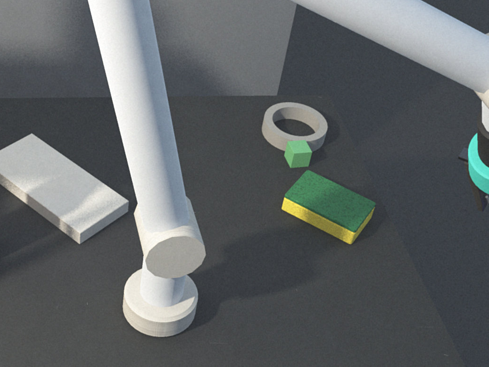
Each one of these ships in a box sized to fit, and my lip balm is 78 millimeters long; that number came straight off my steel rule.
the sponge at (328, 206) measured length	116 millimeters
